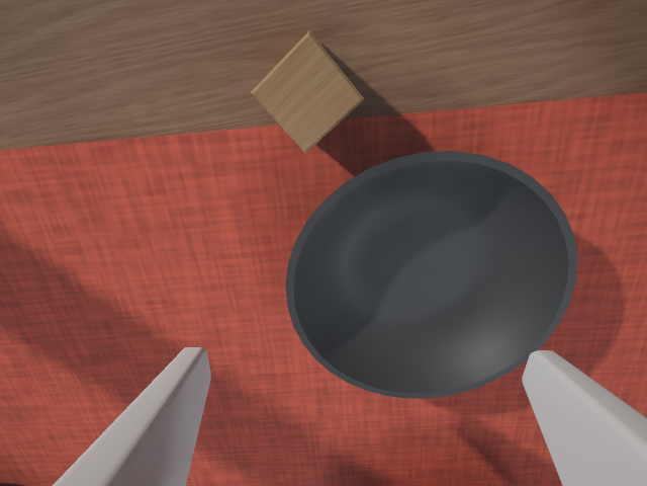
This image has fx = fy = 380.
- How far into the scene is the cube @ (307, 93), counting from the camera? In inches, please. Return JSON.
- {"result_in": 4.6}
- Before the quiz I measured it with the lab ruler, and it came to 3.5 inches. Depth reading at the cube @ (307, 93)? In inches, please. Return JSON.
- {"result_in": 3.5}
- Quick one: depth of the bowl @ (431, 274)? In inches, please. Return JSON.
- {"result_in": 5}
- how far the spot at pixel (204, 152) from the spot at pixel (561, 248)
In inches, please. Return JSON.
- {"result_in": 4.1}
